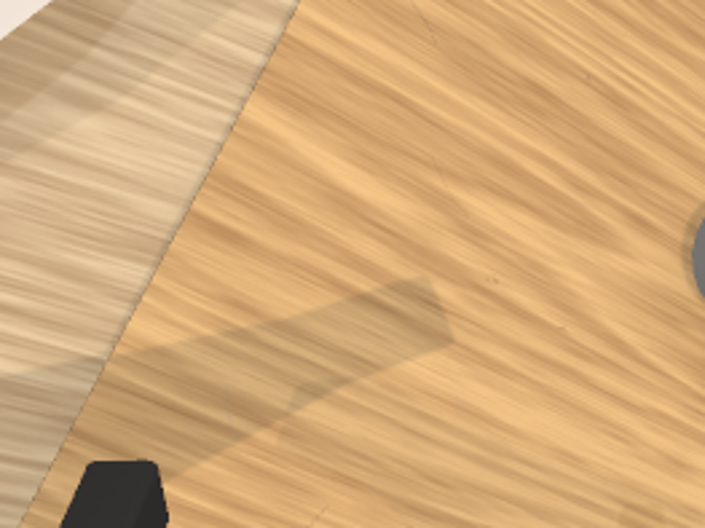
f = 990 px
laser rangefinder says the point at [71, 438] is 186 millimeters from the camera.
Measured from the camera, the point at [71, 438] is 186 millimeters away.
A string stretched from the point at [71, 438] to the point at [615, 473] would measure 113 millimeters.
